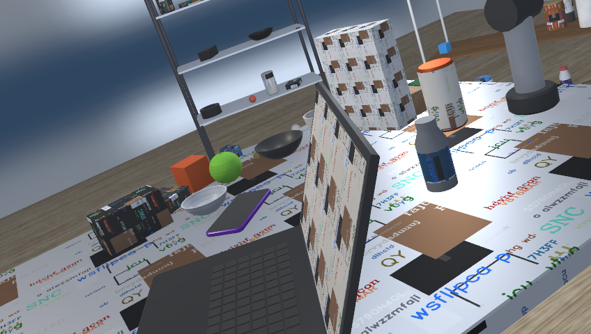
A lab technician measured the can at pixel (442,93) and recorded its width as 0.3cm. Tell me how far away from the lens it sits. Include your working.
0.3cm can't be right, so I'll go by the picture.
Real size ≈ 6.5 cm
Opposite edges: (424, 99), (461, 90)
Size in the image = √((461 - 424)² + (99 - 90)²) = 38 px
Focal length ≈ 580 px
Depth = focal length × real size / size in the image = 580 × 6.5 / 38 = 99.2 cm
